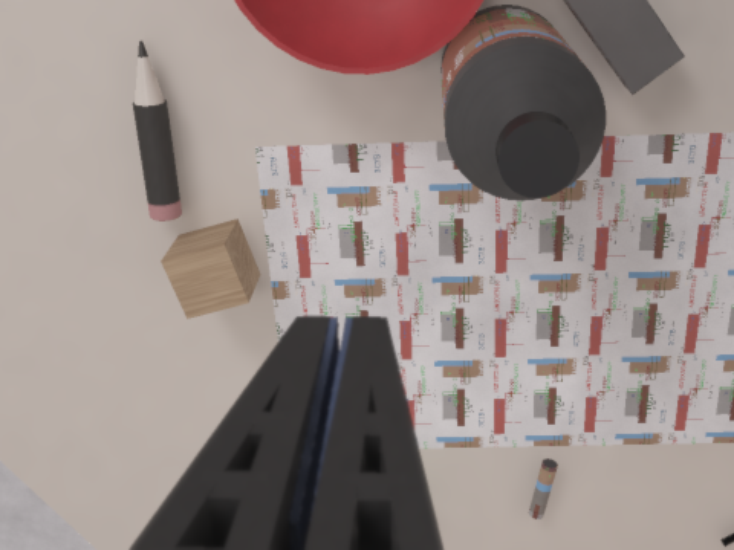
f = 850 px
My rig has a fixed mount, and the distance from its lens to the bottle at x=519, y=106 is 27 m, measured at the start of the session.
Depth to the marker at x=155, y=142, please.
0.465 m
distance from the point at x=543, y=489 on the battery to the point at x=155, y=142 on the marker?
0.329 m
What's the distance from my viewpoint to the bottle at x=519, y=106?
27 m can't be right. It looks like about 0.324 m.
